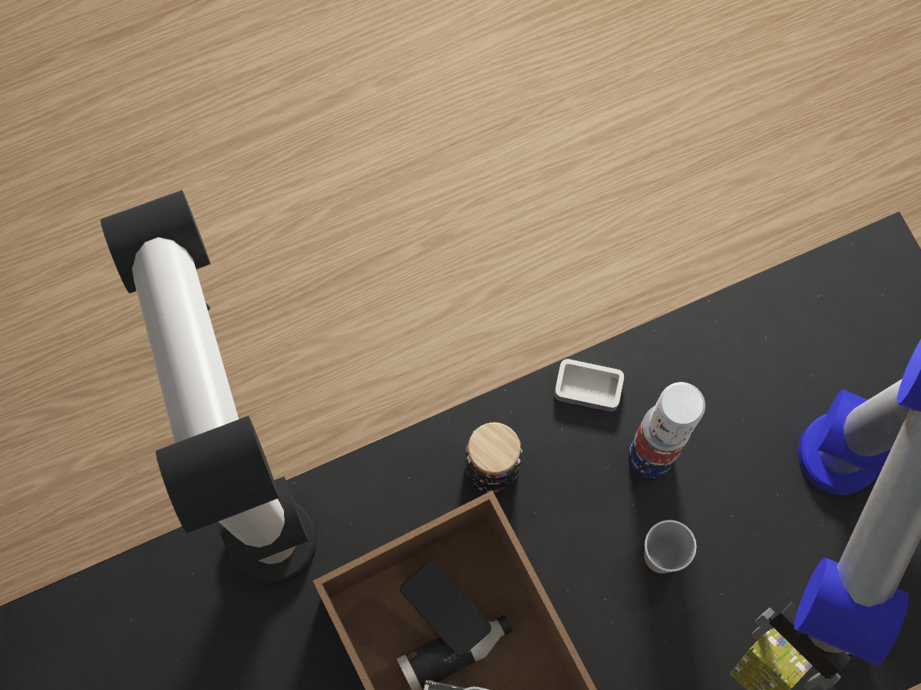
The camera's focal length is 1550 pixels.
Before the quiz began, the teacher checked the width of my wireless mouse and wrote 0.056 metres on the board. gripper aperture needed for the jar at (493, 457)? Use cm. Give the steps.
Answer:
Depth ~ 237.5 cm
Opposite edges: (465, 457), (520, 457)
Size in the image = 520 - 465 = 55 px
Actual size = depth * size in the image / focal length = 237.5 * 55 / 1550 = 8.4 cm
